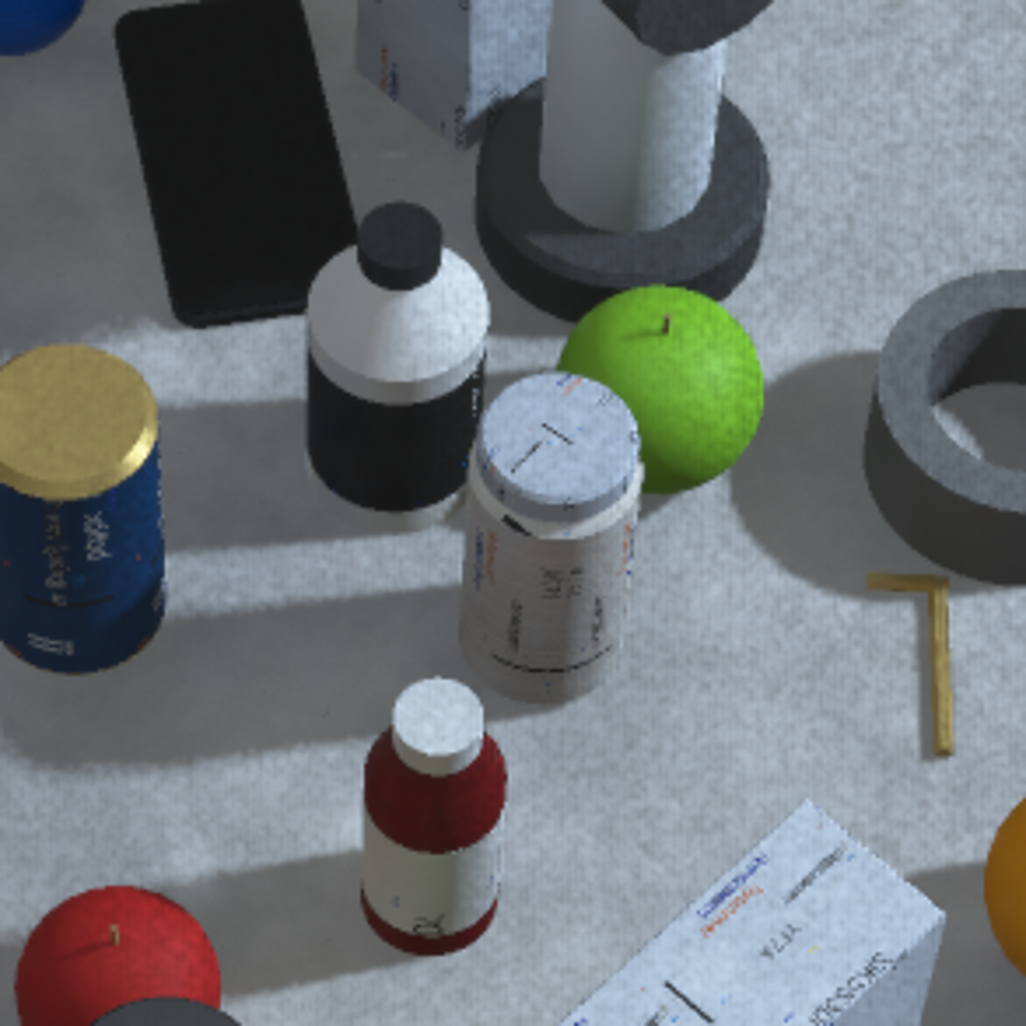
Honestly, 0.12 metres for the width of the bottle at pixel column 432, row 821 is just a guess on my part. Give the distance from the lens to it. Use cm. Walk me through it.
Actual size ≈ 4.6 cm
Opposite edges: (366, 813), (502, 821)
Size in pixels = √((502 - 366)² + (821 - 813)²) = 136 px
Focal length ≈ 4340 px
Depth = focal length × actual size / size in pixels = 4340 × 4.6 / 136 = 146.8 cm
